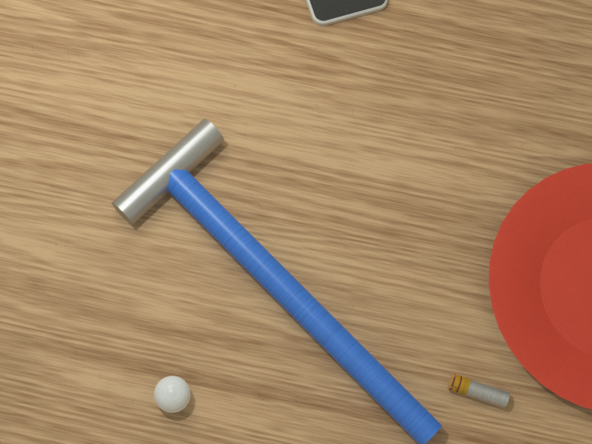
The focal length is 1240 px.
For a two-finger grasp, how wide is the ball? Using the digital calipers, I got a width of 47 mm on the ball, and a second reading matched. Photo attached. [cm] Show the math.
Real size ~ 4.7 cm, as given
No estimate is needed, so the answer is 4.7 cm.
